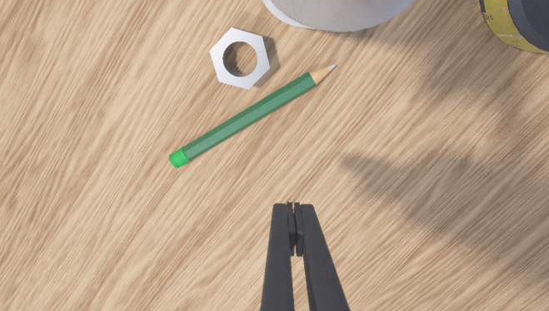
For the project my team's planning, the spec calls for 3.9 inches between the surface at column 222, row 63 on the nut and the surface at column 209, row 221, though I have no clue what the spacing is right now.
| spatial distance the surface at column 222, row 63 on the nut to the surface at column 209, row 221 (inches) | 4.7 |
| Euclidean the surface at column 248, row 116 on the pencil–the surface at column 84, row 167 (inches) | 4.9 |
